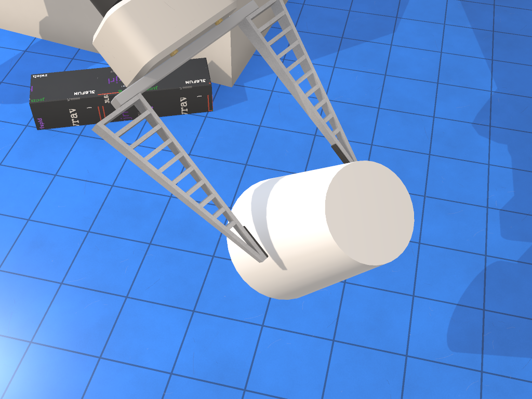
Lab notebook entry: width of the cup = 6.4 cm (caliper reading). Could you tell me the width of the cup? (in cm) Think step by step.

Real size: about 6.4 cm (from the question)
No estimate is needed, so the answer is 6.4 cm.
